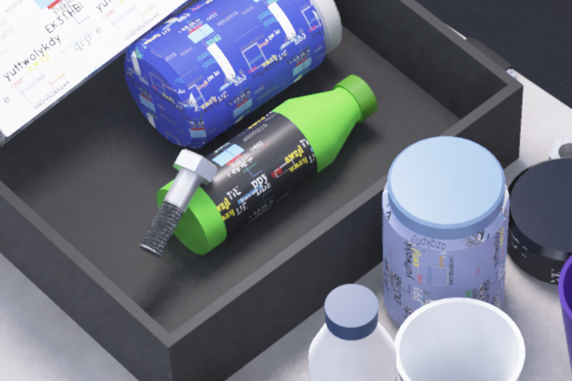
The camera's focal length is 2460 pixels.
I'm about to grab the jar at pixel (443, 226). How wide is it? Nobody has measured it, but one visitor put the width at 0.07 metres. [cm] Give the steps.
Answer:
Distance ≈ 149.5 cm
Edges: (383, 232), (507, 230)
Size in pixels = √((507 − 383)² + (232 − 230)²) = 124 px
True size = distance × size in pixels ÷ focal length = 149.5 × 124 ÷ 2460 = 7.5 cm
